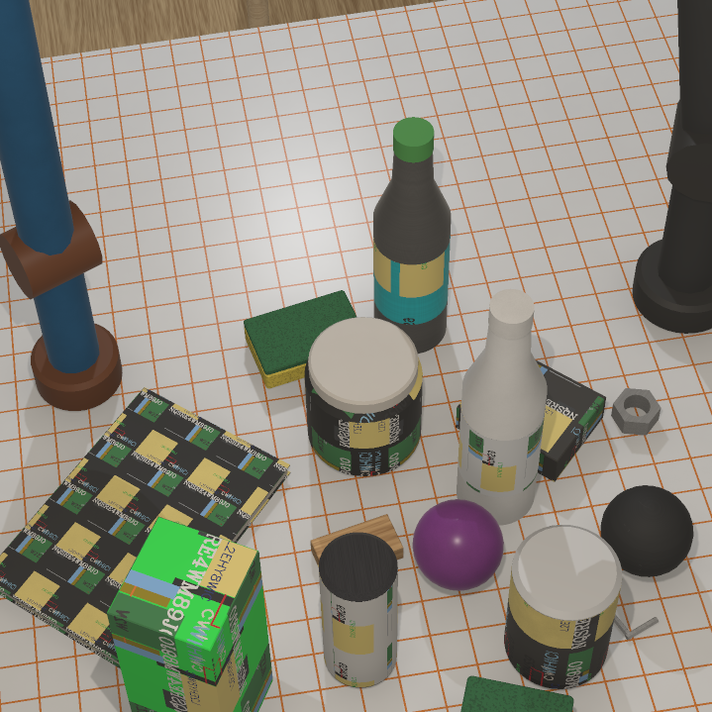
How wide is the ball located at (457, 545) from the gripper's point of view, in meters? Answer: 0.06 meters
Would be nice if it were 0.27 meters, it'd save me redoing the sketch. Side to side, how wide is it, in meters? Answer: 0.06 meters
